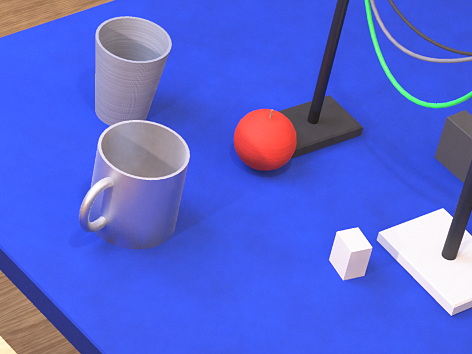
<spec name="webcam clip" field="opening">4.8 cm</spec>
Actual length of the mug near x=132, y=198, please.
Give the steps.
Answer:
Depth ≈ 195.9 cm
Endpoints: (119, 246), (153, 122)
Apparent size = √((153 − 119)² + (246 − 122)²) = 129 px
Focal length ≈ 1950 px
Physical size = depth × apparent size / focal length = 195.9 × 129 / 1950 = 13.0 cm
